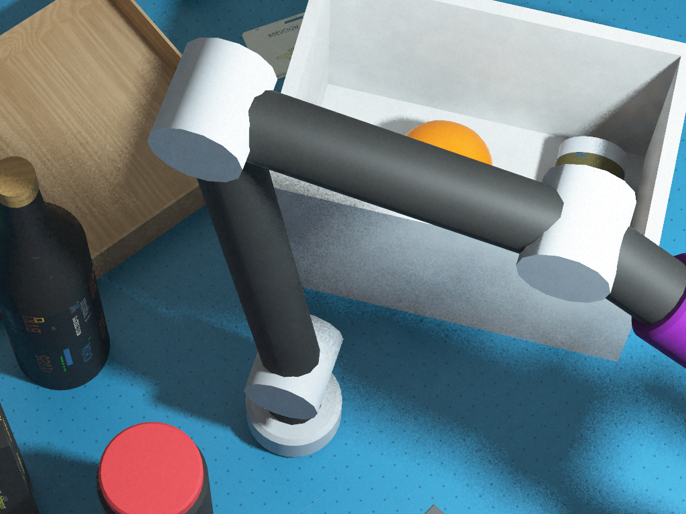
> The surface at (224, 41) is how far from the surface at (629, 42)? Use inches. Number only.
19
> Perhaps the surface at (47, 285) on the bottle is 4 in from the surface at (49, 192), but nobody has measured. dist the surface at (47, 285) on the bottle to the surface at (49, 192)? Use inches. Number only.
10.1
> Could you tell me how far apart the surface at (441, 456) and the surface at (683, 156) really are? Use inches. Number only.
13.5
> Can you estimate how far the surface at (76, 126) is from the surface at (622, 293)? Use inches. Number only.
25.1
